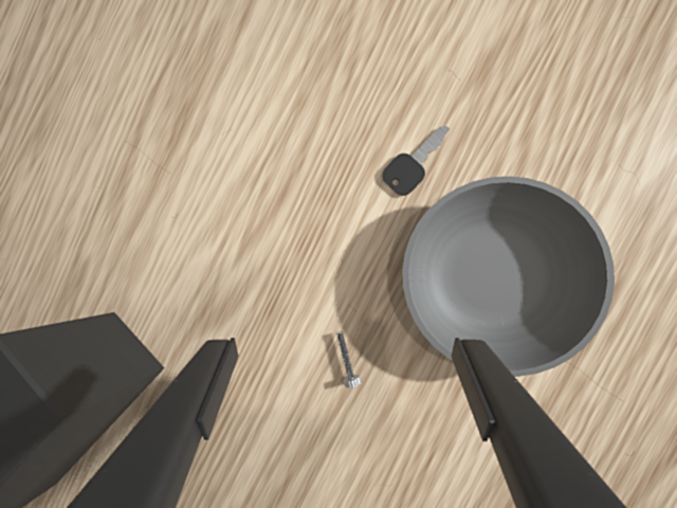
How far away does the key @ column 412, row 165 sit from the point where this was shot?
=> about 186 mm
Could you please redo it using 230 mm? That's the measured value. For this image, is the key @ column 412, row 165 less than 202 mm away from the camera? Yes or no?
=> no
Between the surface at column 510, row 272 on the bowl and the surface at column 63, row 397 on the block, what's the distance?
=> about 273 mm
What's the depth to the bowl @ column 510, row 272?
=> about 219 mm
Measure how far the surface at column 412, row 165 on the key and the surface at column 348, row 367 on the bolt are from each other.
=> about 146 mm
